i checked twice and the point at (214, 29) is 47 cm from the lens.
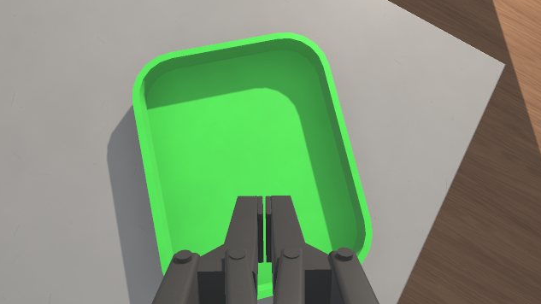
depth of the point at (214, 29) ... 47 cm
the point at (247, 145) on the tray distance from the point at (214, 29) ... 16.4 cm
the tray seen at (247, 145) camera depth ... 44.3 cm
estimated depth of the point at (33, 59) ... 44.7 cm
